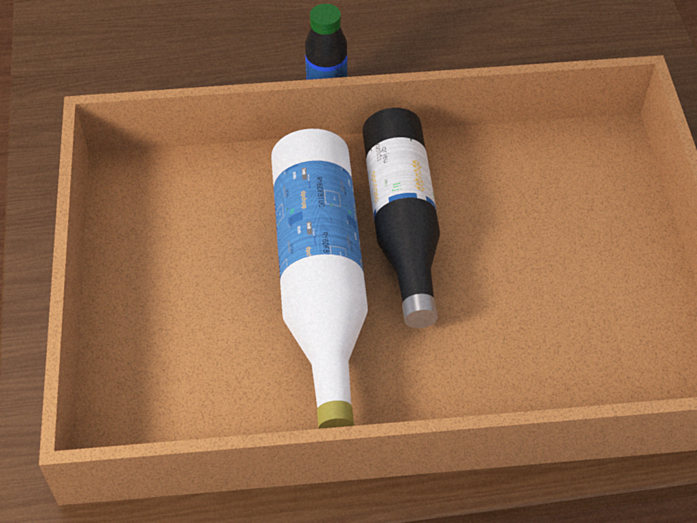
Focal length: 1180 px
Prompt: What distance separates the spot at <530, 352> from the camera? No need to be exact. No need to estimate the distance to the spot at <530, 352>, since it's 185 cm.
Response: 185 cm

